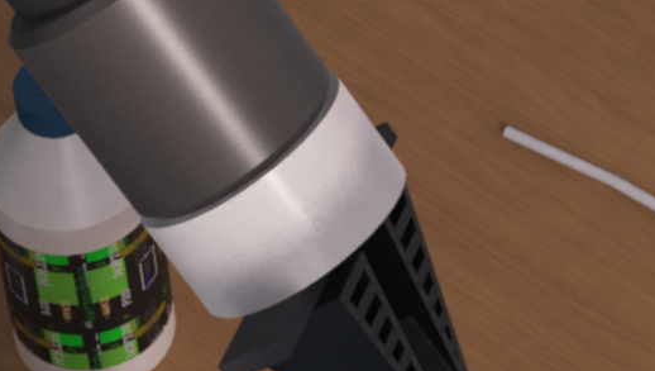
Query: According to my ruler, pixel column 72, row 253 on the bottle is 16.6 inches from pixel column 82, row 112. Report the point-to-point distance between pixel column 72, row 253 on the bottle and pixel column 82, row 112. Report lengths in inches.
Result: Straight line: 16.6 inches.
